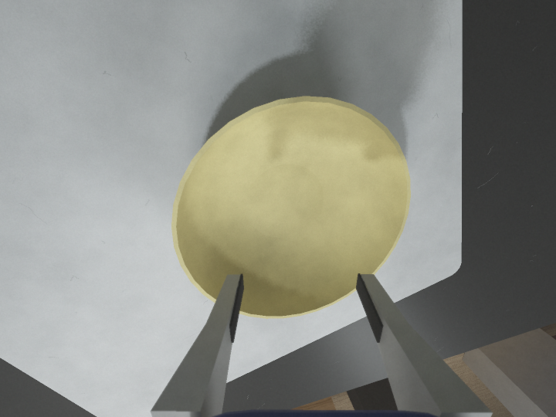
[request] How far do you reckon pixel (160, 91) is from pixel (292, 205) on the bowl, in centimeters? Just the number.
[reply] 13.7
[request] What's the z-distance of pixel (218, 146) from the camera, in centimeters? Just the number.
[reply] 16.9
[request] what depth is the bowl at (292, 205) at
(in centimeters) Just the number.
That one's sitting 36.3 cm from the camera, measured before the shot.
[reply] 36.3
